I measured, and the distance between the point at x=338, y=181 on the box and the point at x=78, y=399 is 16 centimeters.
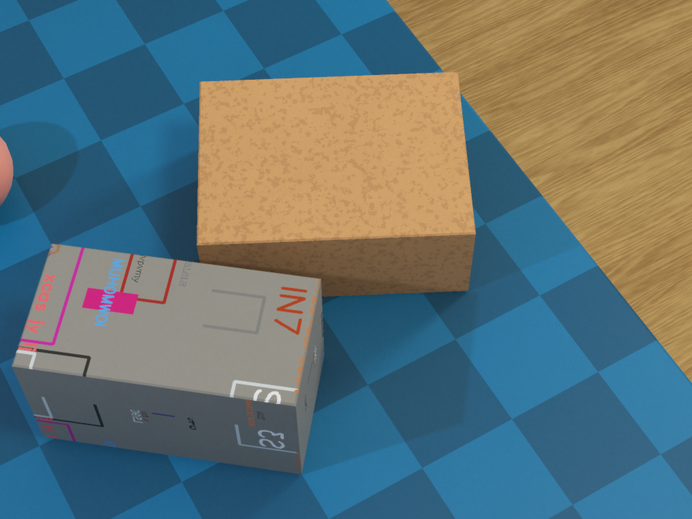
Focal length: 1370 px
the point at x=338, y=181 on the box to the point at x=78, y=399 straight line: 16 centimeters.
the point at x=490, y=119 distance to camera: 179 centimeters.
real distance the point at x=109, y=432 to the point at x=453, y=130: 22 centimeters.
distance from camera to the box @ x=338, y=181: 65 centimeters.
